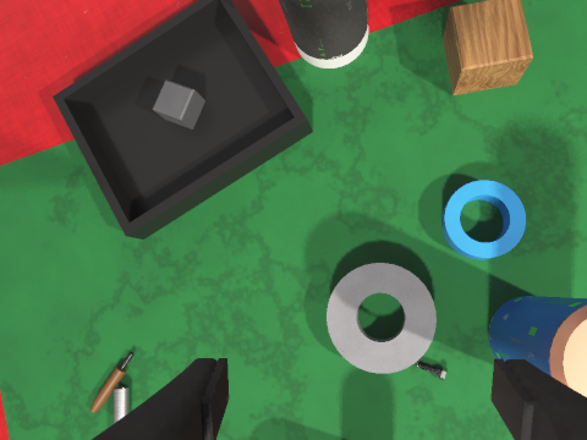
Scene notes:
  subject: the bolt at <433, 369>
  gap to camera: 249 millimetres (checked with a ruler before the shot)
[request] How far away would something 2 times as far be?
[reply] 498 millimetres.
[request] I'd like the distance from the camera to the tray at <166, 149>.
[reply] 296 millimetres.
